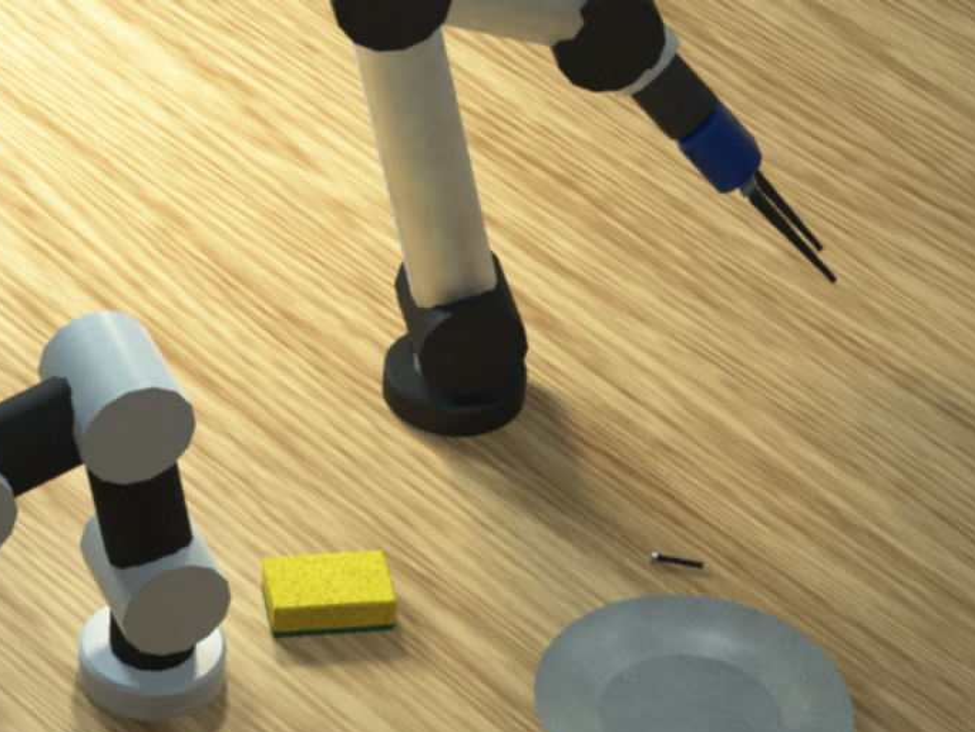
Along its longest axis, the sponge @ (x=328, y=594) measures 0.11 m.
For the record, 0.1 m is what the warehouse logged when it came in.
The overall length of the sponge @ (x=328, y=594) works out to 0.1 m.
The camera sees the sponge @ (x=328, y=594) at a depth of 2.94 m.
